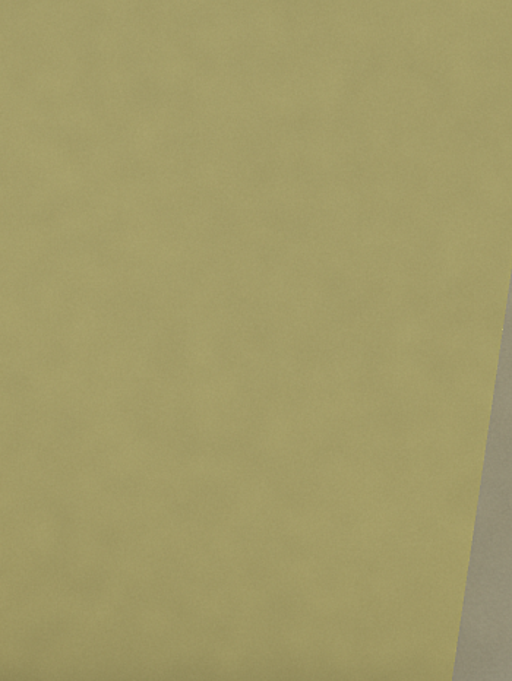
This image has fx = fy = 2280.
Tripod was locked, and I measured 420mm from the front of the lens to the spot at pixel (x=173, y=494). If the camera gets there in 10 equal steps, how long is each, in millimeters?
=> It works out to 42mm.
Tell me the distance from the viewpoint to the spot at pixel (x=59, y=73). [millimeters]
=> That's 363mm.
